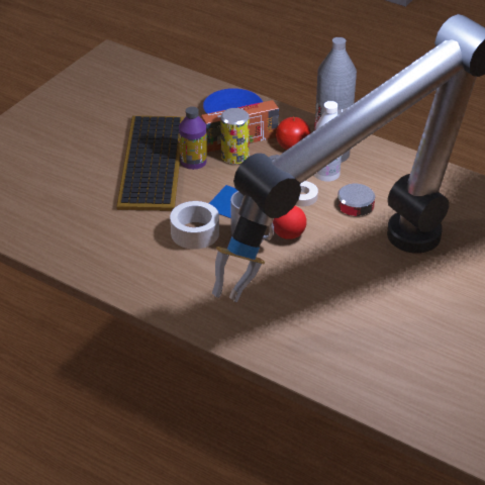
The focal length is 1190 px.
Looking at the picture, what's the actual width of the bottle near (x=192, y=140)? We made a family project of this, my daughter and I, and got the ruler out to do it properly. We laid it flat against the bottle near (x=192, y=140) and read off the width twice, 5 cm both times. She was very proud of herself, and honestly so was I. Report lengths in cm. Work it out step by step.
Actual size ≈ 5.0 cm (from the question)
So the width is 5.0 cm.
